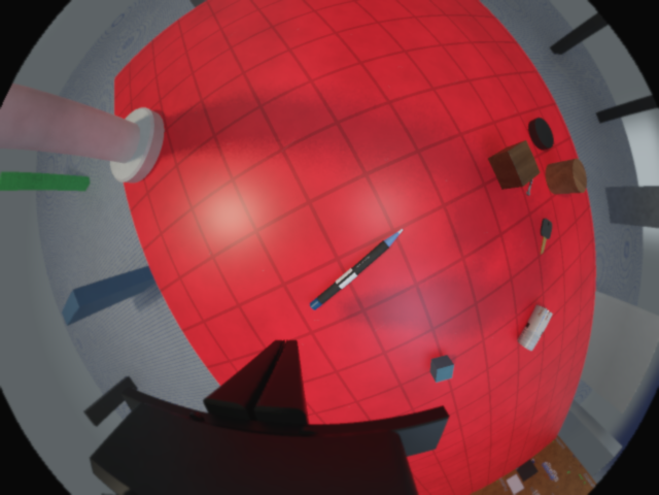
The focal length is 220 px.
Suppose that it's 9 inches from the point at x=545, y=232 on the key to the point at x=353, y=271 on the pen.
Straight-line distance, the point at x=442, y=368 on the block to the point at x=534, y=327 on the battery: 5.1 inches.
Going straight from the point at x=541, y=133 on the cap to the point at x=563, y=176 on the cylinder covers 2.1 inches.
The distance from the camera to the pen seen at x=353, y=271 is 7 inches.
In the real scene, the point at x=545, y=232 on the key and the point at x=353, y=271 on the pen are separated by 9 inches, point to point.
